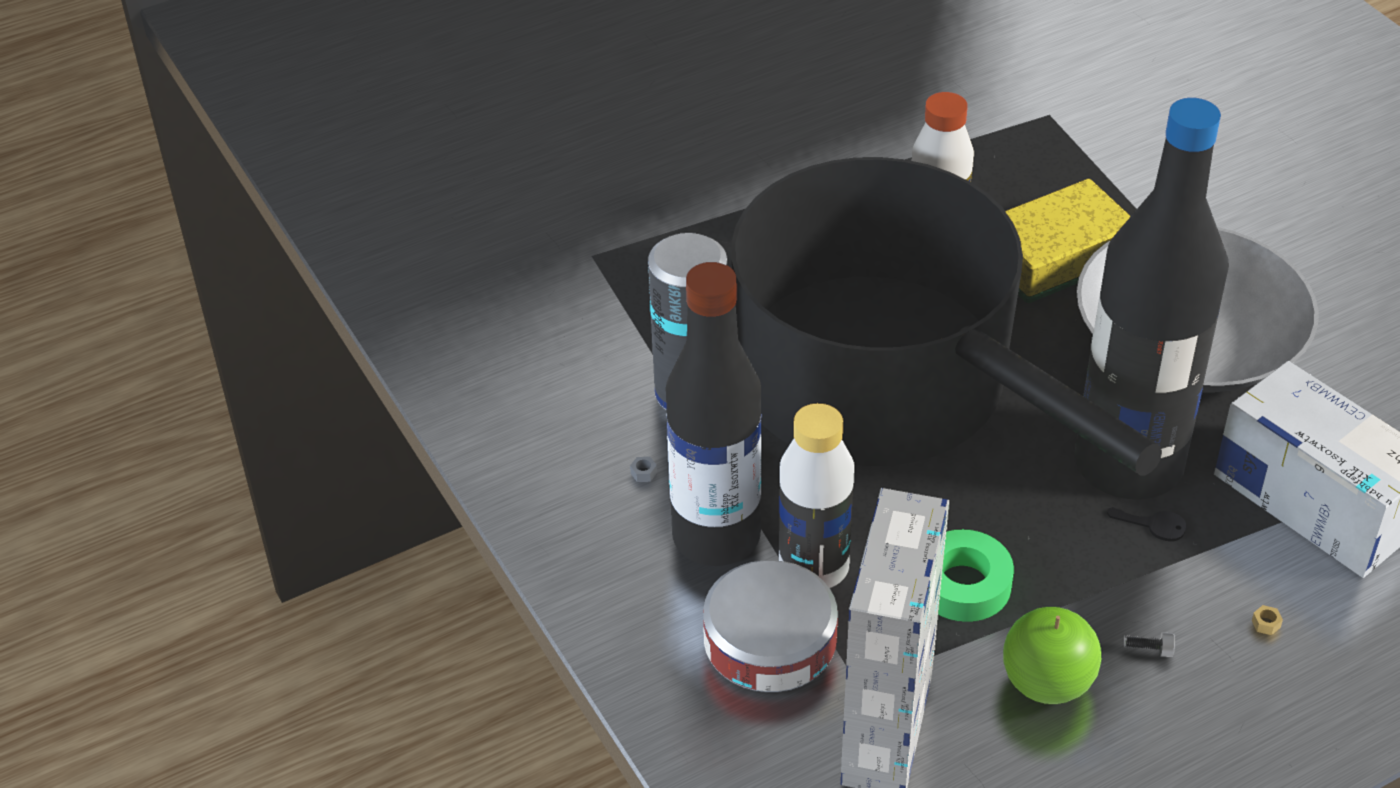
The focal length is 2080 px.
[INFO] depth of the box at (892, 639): 115 centimeters
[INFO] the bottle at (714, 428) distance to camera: 129 centimeters
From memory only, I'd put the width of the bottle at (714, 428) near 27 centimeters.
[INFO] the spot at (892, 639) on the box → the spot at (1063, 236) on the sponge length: 50 centimeters
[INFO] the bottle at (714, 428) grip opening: 6 centimeters
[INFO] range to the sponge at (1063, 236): 155 centimeters
